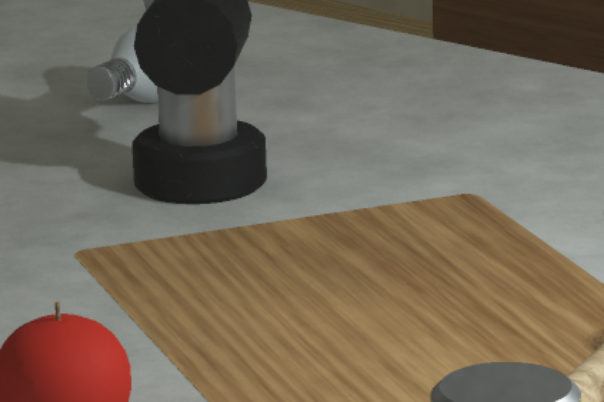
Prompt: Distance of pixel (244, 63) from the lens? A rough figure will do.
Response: 2.3 meters

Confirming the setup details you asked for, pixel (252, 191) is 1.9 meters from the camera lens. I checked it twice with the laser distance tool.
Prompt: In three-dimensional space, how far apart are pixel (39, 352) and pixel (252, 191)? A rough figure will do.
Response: 0.4 meters

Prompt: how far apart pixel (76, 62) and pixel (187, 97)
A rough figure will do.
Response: 0.3 meters

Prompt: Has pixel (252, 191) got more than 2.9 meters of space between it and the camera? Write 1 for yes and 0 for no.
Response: 0

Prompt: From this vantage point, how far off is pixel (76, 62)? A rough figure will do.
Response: 2.2 meters

